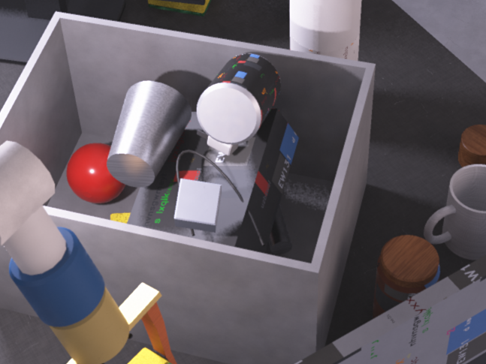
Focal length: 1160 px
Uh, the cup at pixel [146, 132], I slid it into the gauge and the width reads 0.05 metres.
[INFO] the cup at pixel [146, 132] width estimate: 0.05 metres
